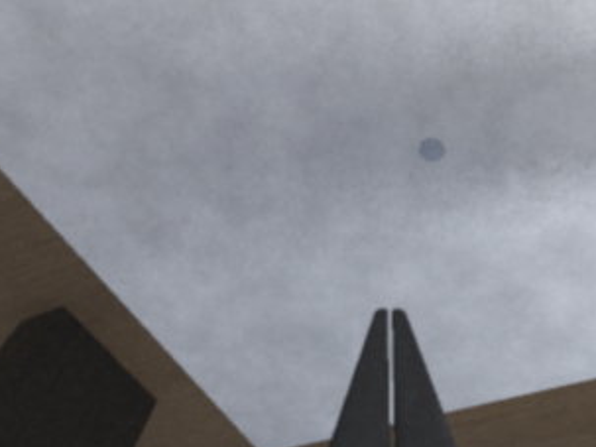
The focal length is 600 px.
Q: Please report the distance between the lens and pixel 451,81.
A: approx. 41.8 cm
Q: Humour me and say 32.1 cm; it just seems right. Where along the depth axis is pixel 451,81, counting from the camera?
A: approx. 41.8 cm
